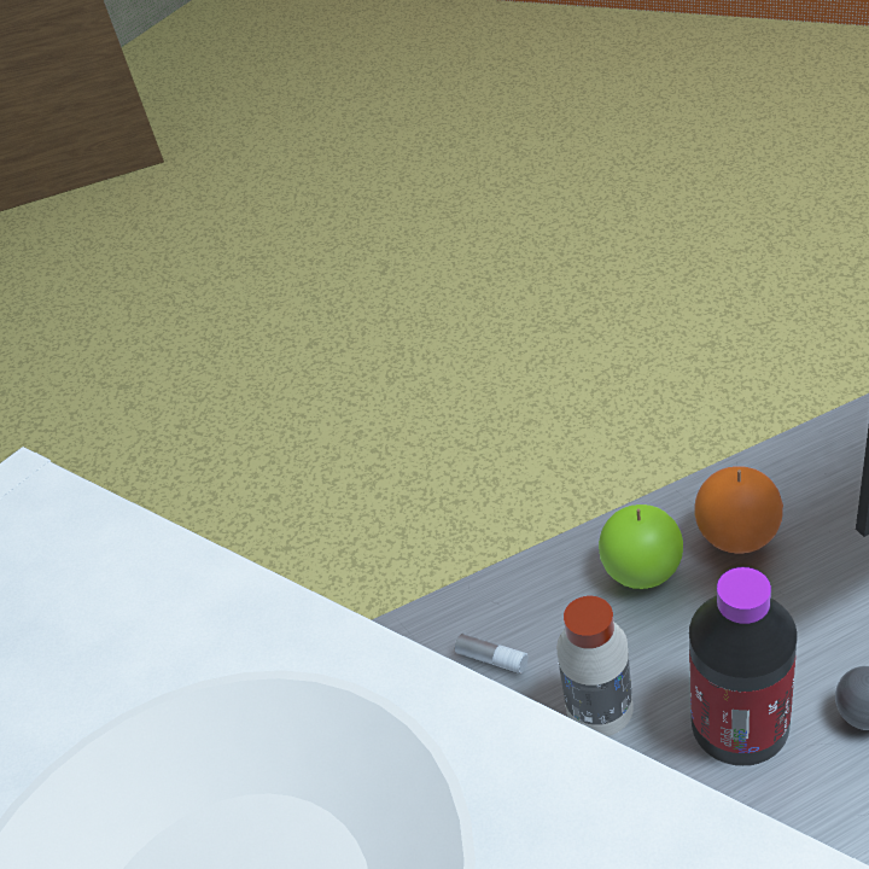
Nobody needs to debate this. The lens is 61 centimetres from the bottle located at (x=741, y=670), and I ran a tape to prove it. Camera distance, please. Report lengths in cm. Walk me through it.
Distance = 61.0 cm, as given
No estimate is needed, so the answer is 61.0 cm.
